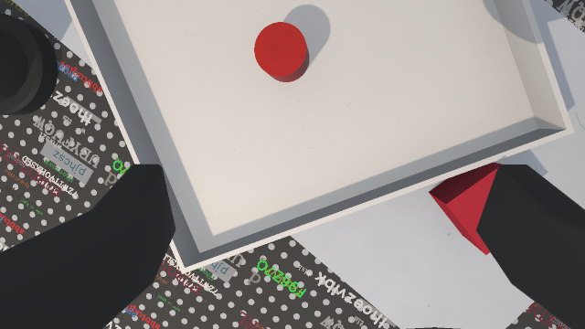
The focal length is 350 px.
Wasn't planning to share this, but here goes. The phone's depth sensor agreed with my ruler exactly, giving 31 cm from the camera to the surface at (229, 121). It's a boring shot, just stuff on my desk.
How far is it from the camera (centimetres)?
31 cm

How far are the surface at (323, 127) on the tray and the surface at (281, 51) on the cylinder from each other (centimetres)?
About 7.4 cm

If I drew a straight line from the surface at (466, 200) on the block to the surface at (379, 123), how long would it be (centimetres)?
About 9 cm

